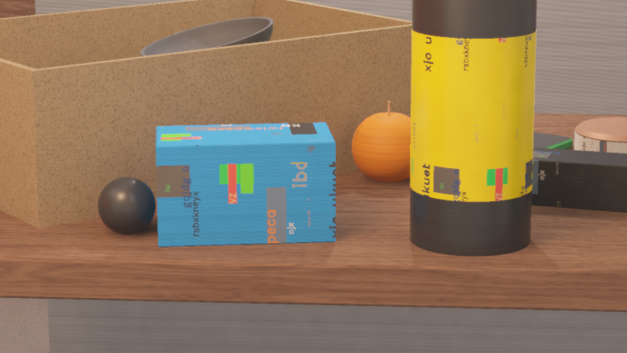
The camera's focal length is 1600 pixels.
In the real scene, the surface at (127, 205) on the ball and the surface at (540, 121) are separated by 54.8 cm, point to point.
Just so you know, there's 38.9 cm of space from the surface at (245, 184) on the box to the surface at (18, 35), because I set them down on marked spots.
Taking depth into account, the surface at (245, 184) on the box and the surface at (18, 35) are 38.9 cm apart.
